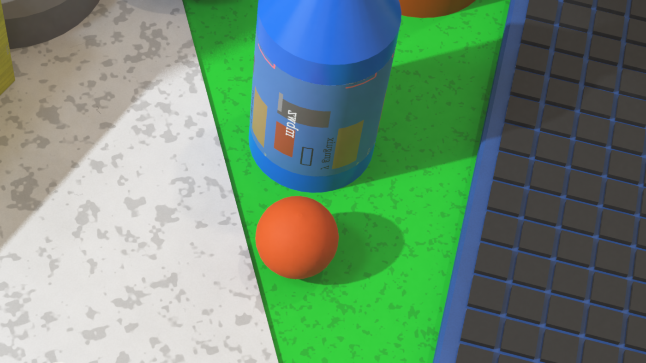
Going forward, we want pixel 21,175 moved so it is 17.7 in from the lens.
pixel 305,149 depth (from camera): 24.1 in
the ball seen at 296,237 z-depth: 23 in
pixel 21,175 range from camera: 24.8 in
